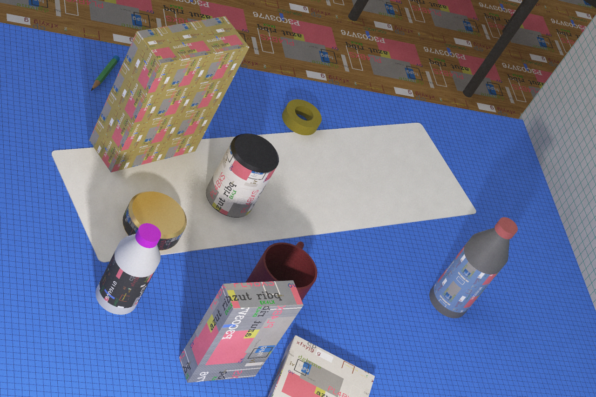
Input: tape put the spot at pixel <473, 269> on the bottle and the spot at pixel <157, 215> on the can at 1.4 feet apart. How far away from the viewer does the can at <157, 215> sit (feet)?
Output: 5.6 feet
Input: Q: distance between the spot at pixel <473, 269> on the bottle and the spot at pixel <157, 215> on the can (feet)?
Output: 1.4 feet
